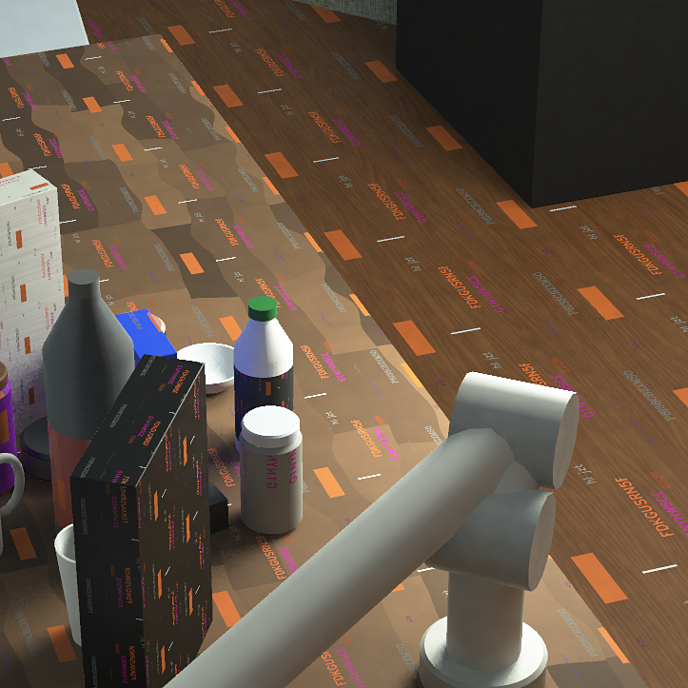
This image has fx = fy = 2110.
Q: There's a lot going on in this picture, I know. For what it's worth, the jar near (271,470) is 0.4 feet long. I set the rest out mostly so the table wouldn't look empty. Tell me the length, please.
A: 0.4 feet.
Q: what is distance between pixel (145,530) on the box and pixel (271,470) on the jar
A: 1.1 feet.
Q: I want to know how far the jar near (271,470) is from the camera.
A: 6.4 feet.
